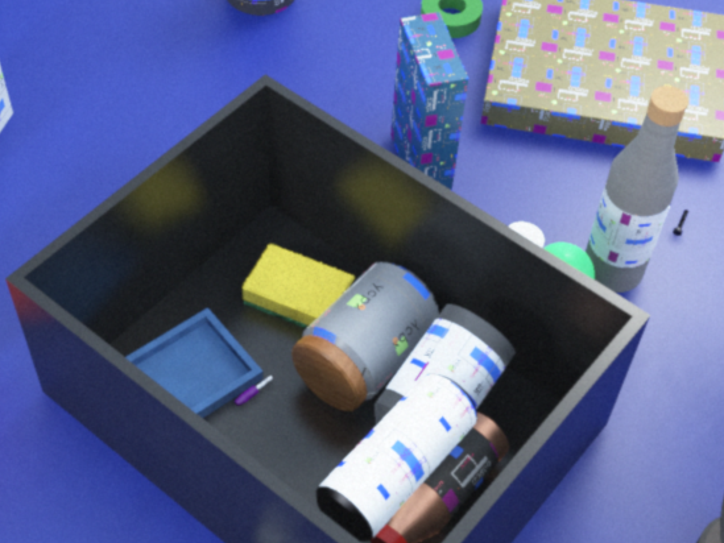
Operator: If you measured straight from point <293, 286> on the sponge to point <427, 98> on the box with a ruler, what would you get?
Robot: 21.2 centimetres
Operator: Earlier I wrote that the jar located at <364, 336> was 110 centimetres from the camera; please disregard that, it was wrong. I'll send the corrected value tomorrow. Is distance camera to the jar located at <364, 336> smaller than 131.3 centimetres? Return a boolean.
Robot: True
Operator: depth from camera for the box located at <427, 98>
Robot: 110.9 centimetres
